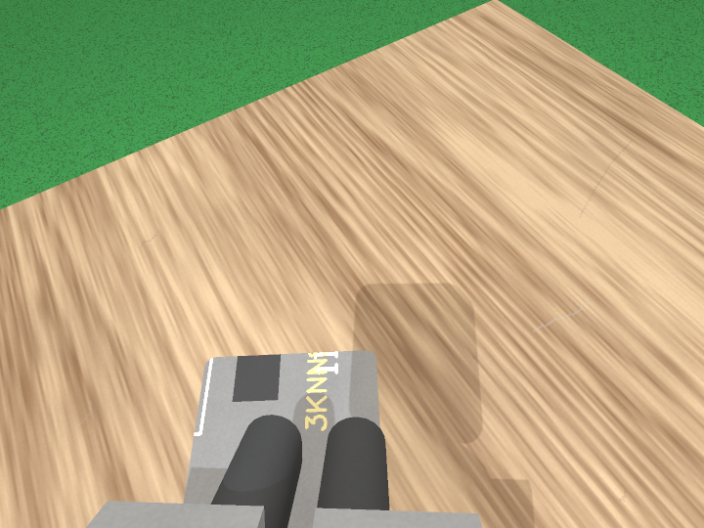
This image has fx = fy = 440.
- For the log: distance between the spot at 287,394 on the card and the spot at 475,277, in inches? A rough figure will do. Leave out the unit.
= 3
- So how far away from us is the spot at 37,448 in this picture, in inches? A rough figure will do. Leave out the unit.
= 5
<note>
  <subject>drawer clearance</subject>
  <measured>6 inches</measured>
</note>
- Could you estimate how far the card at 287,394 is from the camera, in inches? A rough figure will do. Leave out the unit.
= 5
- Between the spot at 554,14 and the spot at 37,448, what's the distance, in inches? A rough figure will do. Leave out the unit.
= 80
